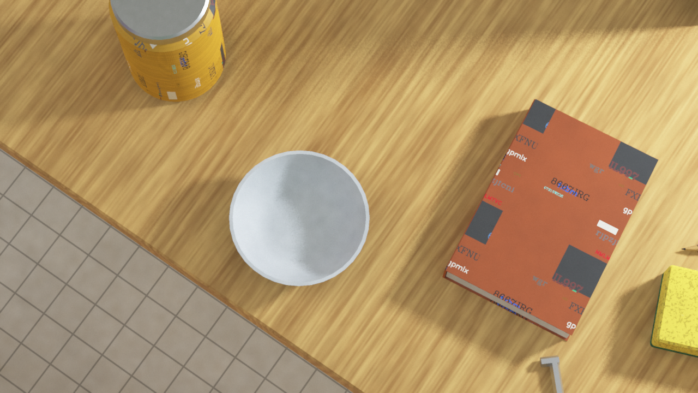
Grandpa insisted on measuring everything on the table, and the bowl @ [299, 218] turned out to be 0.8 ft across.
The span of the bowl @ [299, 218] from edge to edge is 0.8 ft.
